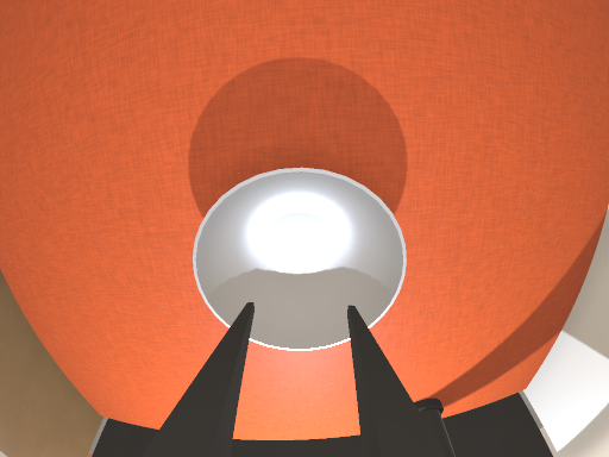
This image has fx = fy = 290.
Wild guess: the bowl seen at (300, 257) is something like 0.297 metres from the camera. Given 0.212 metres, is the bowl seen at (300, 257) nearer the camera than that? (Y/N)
N.
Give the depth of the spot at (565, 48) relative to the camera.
0.193 metres.
